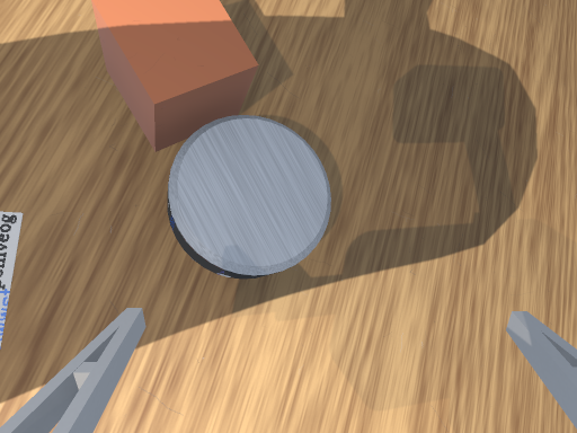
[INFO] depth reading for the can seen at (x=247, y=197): 18.4 centimetres
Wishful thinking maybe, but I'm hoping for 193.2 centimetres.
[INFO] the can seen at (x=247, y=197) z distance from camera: 18.4 centimetres
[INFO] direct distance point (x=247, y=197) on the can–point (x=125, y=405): 11.5 centimetres
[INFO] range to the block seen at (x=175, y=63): 16.7 centimetres
